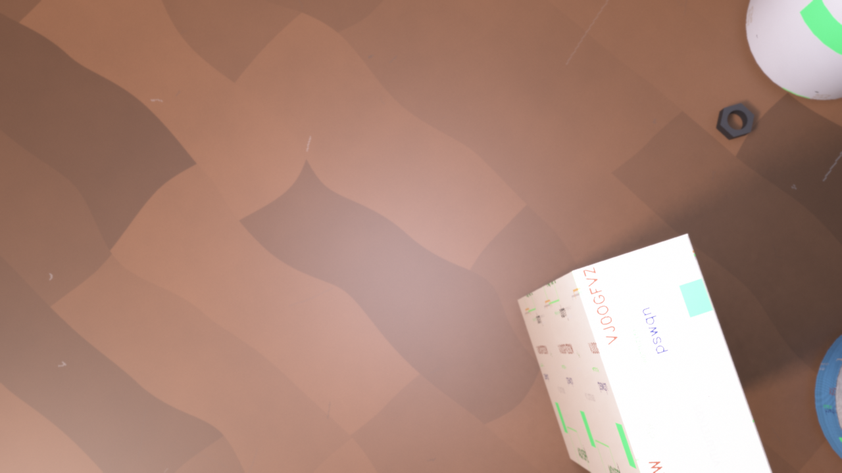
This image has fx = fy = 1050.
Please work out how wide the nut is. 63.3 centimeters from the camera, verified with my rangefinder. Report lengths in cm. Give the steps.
Depth = 63.3 cm (given)
Edges: (722, 109), (747, 133)
Size in the image = √((747 − 722)² + (133 − 109)²) = 35 px
Physical size = depth × size in the image / focal length = 63.3 × 35 / 1050 = 2.1 cm
